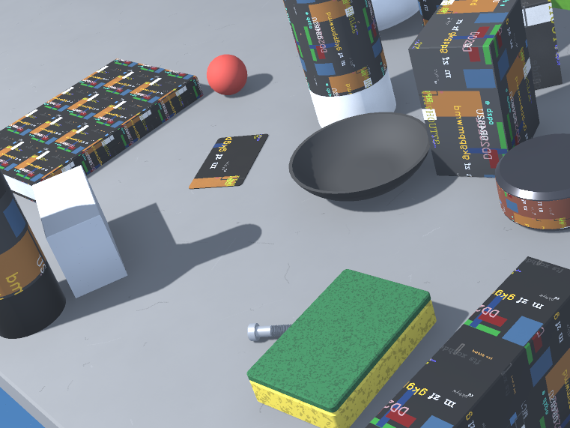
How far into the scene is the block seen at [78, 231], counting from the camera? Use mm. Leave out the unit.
782

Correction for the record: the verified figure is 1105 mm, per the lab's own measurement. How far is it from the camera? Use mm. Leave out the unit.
1105

